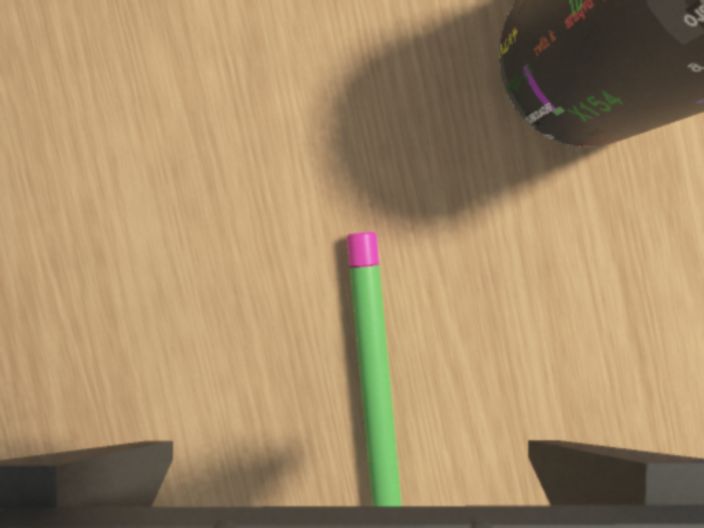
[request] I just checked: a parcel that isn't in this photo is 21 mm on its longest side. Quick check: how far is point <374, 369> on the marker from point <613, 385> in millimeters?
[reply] About 105 mm
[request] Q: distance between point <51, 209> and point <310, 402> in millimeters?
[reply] About 132 mm
